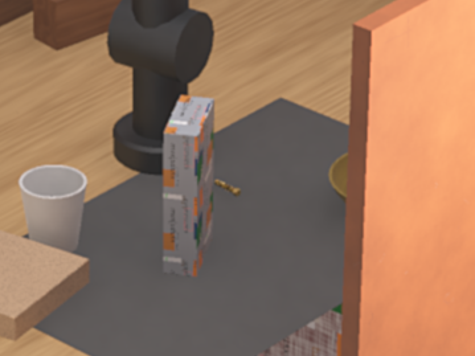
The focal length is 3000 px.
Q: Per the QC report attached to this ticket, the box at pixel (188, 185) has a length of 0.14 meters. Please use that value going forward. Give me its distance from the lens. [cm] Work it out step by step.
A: True span = 14.0 cm (given)
Edges: (187, 274), (189, 97)
Span in pixels = √((189 - 187)² + (274 - 97)²) = 177 px
Distance = focal length · true span / span in pixels = 3000 · 14.0 / 177 = 237.3 cm
